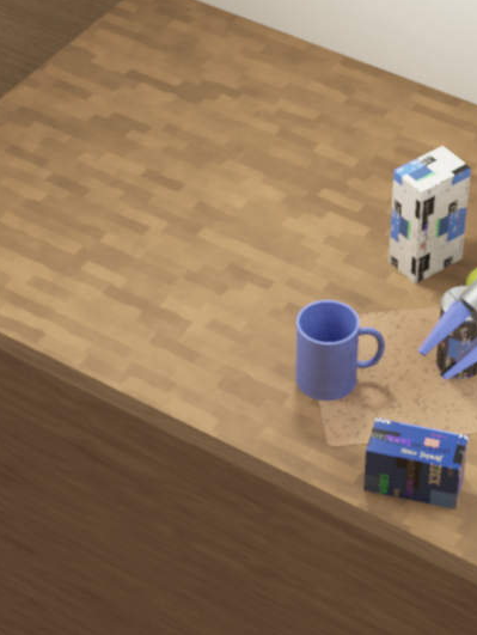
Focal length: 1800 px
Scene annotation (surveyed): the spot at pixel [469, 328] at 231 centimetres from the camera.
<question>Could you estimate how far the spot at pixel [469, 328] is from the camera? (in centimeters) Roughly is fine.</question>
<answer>231 centimetres</answer>
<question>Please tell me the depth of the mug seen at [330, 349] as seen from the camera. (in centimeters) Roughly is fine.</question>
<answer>229 centimetres</answer>
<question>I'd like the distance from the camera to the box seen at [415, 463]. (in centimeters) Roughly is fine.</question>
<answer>219 centimetres</answer>
